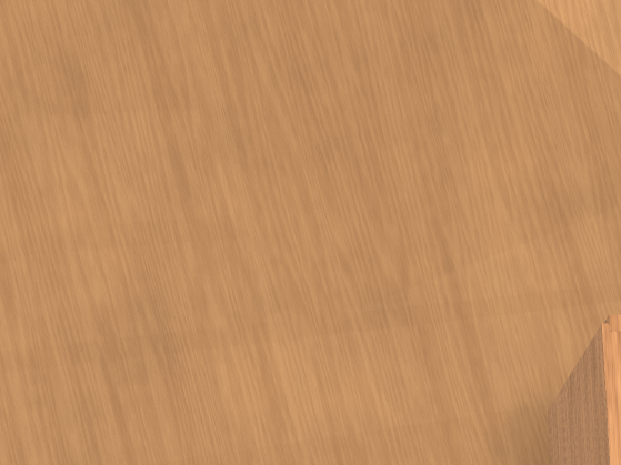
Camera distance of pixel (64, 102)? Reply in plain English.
The camera is separated from pixel (64, 102) by 241 cm.

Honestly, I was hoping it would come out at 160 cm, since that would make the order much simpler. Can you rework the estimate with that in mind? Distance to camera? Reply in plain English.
The range from the camera to pixel (64, 102) is 241 cm.

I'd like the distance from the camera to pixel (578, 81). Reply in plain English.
Pixel (578, 81) is at a depth of 242 cm.

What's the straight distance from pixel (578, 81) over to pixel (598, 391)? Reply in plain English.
Measured in 3D, the distance from pixel (578, 81) to pixel (598, 391) is 37 cm.

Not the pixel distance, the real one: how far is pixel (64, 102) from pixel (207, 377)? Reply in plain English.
Measured point to point, pixel (64, 102) and pixel (207, 377) are 17 cm apart.

